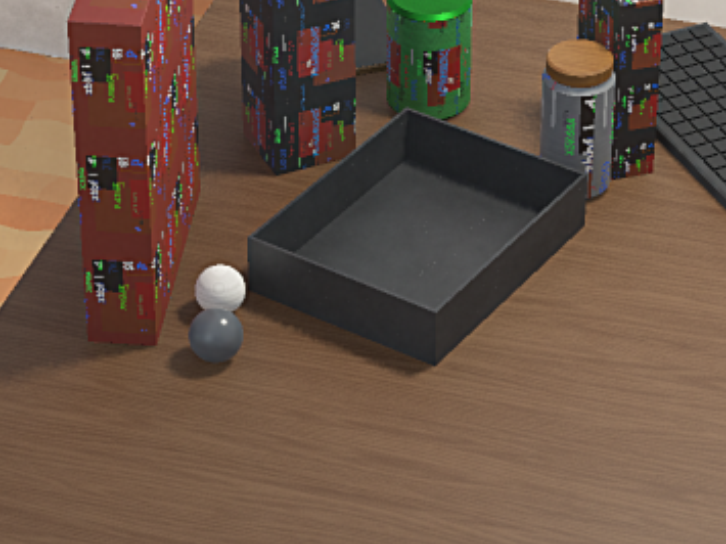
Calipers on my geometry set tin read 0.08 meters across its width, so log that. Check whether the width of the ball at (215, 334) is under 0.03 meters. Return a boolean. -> false
